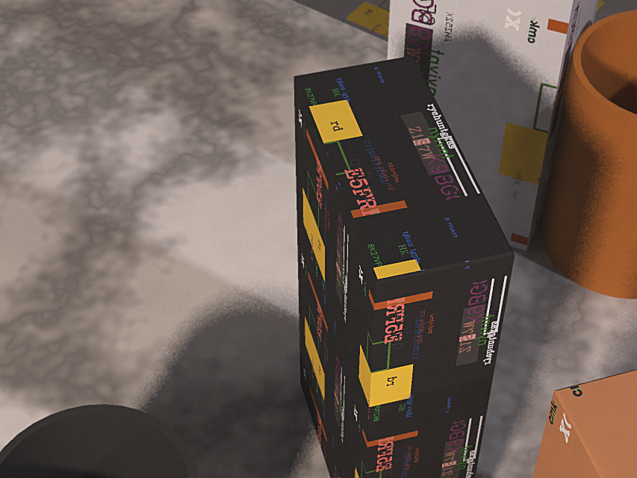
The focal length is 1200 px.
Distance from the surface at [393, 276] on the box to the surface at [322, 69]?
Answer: 33.5 cm.
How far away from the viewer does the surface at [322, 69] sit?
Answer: 64 cm.
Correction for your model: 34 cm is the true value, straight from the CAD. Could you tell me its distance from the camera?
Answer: 34 cm.
